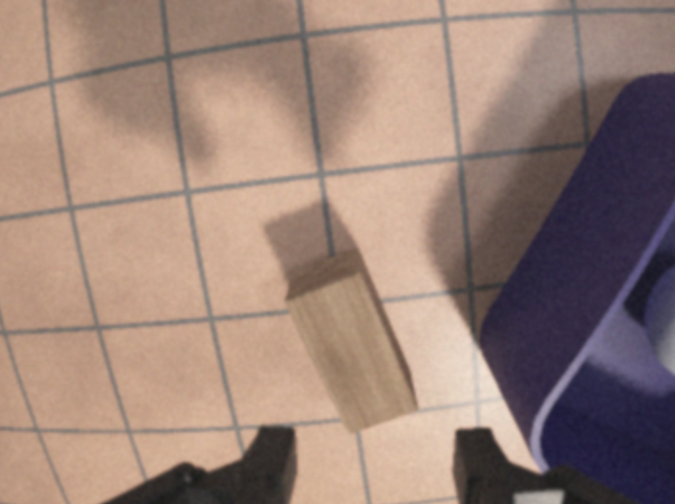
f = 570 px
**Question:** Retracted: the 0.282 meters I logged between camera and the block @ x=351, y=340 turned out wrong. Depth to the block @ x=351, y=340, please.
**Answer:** Estimated at 0.215 meters.

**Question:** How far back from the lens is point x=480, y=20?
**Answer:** About 0.218 meters from the camera.

